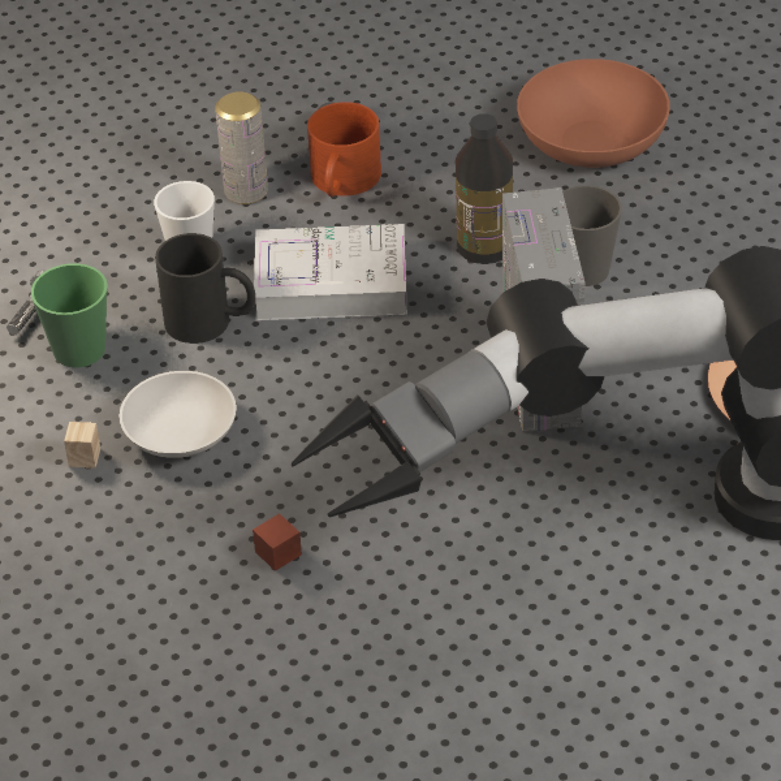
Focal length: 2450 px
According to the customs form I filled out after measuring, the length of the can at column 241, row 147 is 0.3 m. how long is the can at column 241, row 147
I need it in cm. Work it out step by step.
Real size ≈ 30.0 cm (from the question)
Answer: 30.0 cm
